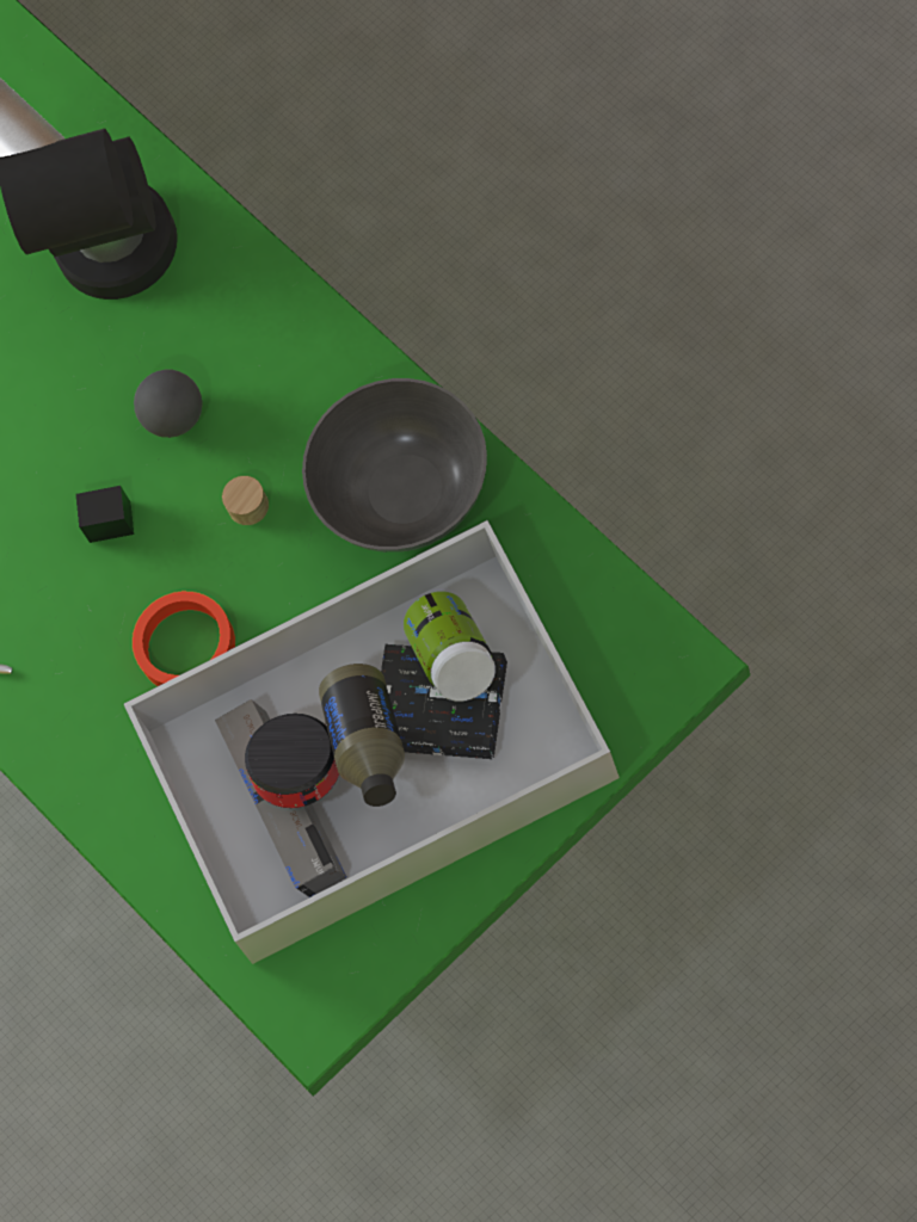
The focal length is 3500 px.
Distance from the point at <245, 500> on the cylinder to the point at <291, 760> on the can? About 0.3 meters.
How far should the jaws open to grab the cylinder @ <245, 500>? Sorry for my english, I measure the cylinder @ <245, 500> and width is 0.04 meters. No need to estimate: it's 0.04 meters.
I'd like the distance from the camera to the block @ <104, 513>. Depth: 3.45 meters.
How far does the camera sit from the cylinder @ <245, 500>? The camera is 3.45 meters from the cylinder @ <245, 500>.
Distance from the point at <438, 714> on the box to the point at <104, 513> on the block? I get 0.4 meters.
